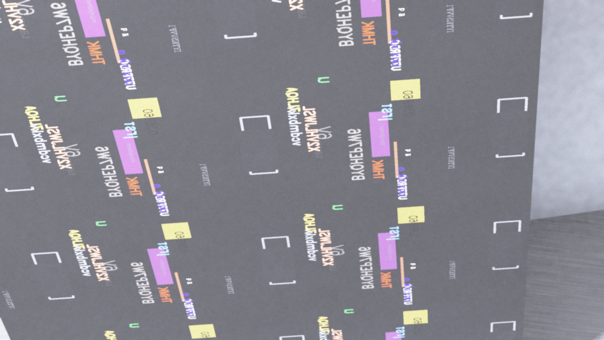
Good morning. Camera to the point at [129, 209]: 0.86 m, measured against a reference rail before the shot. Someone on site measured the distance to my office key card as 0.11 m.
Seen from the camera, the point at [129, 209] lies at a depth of 0.86 m.
